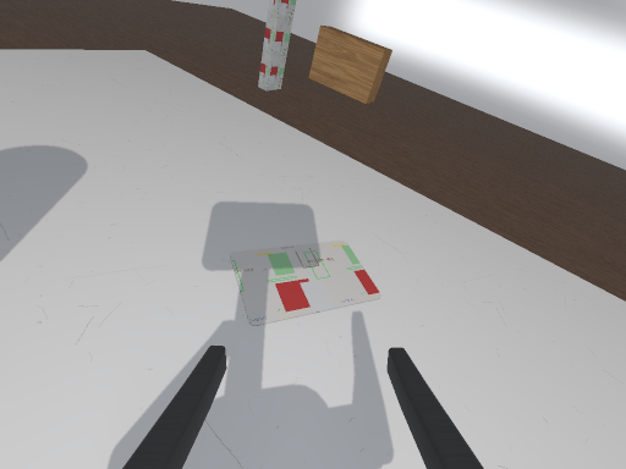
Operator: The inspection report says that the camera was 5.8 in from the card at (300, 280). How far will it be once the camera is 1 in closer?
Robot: 4.8 in.
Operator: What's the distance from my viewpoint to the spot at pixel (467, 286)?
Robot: 6.9 in.
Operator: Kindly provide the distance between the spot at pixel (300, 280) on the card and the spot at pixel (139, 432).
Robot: 3.2 in.
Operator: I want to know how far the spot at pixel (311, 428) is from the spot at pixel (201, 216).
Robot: 4.5 in.
